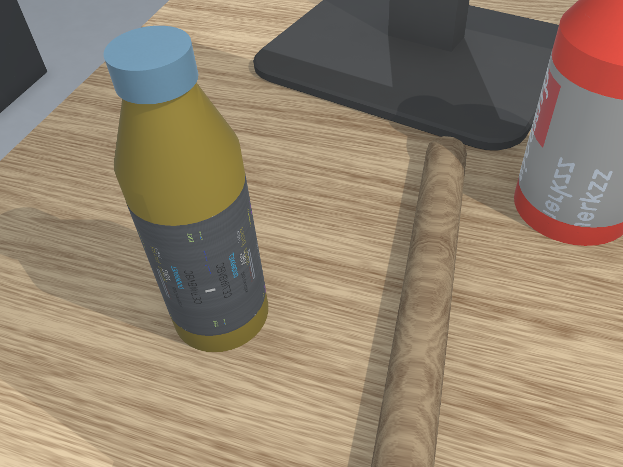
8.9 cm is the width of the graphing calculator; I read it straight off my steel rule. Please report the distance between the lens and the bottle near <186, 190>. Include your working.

Real size ~ 4.9 cm
Edges: (128, 209), (243, 166)
Size in the image = sqrt((243 - 128)**2 + (209 - 166)**2) = 123 px
Focal length ~ 600 px
Distance = focal length * real size / size in the image = 600 * 4.9 / 123 = 23.9 cm
